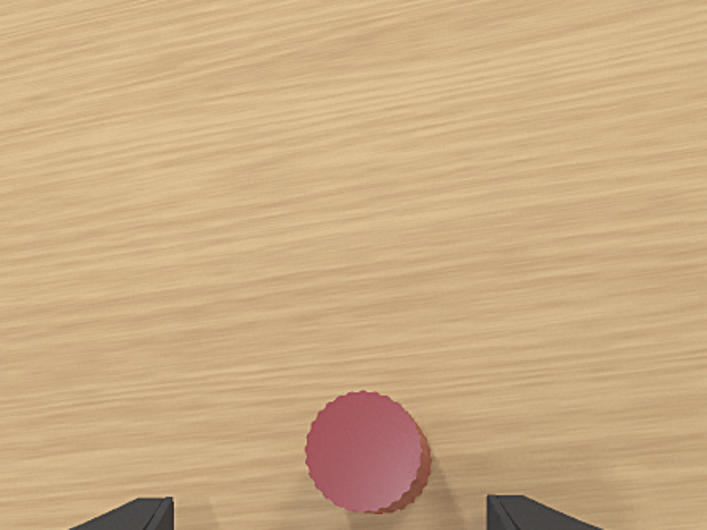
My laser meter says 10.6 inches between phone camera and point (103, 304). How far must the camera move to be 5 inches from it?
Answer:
5.6 inches
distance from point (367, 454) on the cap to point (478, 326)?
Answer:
2.6 inches
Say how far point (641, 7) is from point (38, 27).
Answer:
10.2 inches
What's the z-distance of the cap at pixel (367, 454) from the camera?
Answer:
7.8 inches
